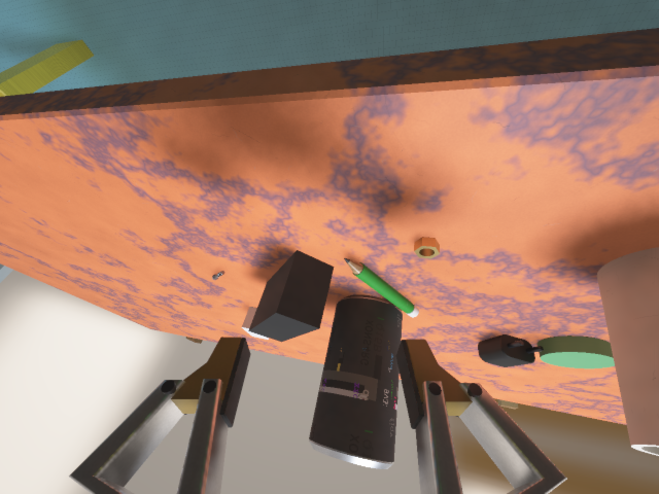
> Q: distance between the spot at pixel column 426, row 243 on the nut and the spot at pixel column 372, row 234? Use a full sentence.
The segment joining the spot at pixel column 426, row 243 on the nut and the spot at pixel column 372, row 234 has a length of 3.3 centimeters.
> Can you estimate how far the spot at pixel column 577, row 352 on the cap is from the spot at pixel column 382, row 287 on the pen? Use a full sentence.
The spot at pixel column 382, row 287 on the pen and the spot at pixel column 577, row 352 on the cap are 17.3 centimeters apart.
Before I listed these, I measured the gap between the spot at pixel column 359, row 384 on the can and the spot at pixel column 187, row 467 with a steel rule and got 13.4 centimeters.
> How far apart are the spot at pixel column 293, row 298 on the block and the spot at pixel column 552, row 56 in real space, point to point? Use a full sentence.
Taking depth into account, the spot at pixel column 293, row 298 on the block and the spot at pixel column 552, row 56 are 16.1 centimeters apart.
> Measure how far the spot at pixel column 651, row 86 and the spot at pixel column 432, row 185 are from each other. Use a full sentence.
Between the spot at pixel column 651, row 86 and the spot at pixel column 432, row 185, the distance is 6.4 centimeters.
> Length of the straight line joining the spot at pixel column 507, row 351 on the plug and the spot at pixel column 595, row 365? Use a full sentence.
The distance from the spot at pixel column 507, row 351 on the plug to the spot at pixel column 595, row 365 is 7 centimeters.
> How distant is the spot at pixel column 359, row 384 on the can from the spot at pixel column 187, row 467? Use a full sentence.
From the spot at pixel column 359, row 384 on the can to the spot at pixel column 187, row 467 it is 13.4 centimeters.
